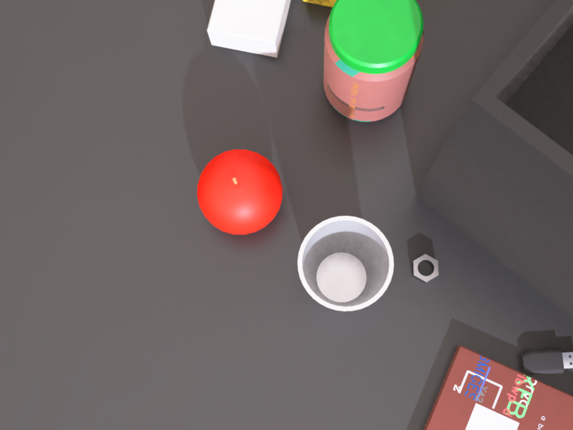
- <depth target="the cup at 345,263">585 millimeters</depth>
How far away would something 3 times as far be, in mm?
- 1755 millimeters.
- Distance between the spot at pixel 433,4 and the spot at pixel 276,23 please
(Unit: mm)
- 139 millimeters.
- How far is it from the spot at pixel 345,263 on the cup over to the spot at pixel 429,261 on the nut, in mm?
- 66 millimeters.
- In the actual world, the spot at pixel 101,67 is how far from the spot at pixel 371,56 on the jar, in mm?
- 252 millimeters.
